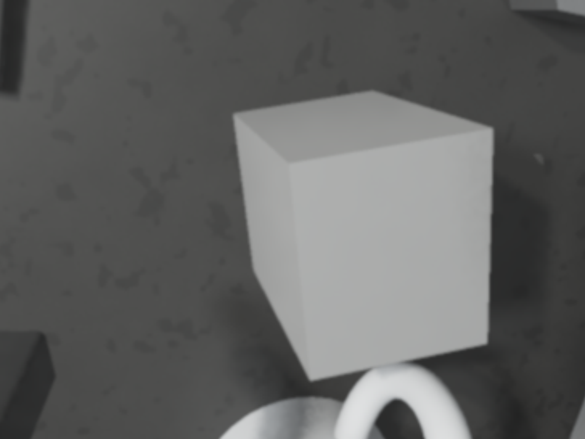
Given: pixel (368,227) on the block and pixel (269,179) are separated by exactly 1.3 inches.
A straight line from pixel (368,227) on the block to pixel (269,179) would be 1.3 inches long.
